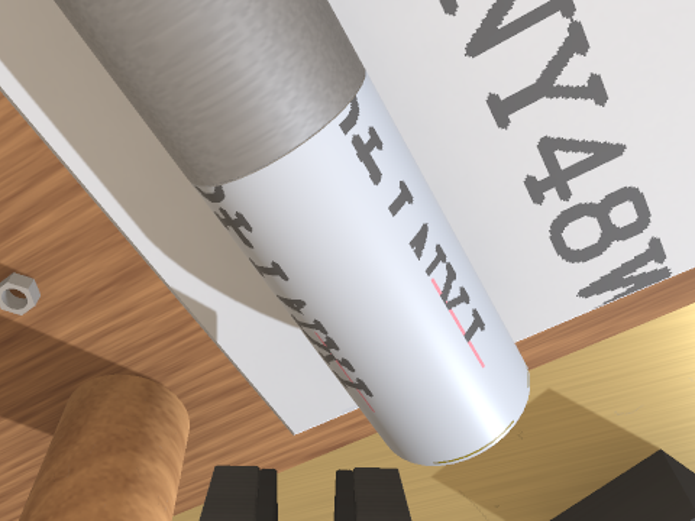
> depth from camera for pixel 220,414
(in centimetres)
21.4 centimeters
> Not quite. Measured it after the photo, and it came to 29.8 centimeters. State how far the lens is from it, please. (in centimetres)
29.8 centimeters
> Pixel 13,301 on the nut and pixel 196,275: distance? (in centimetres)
17.9 centimeters
